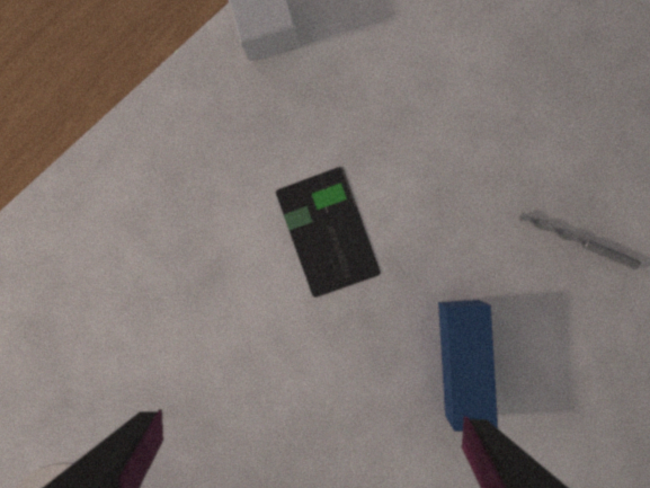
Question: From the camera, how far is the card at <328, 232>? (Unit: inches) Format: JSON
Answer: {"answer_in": 15.4}

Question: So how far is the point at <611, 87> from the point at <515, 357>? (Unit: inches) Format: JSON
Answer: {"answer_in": 8.1}

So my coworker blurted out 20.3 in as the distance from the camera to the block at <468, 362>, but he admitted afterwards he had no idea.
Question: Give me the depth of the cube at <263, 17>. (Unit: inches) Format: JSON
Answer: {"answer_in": 13.9}

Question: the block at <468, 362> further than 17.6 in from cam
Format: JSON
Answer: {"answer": false}

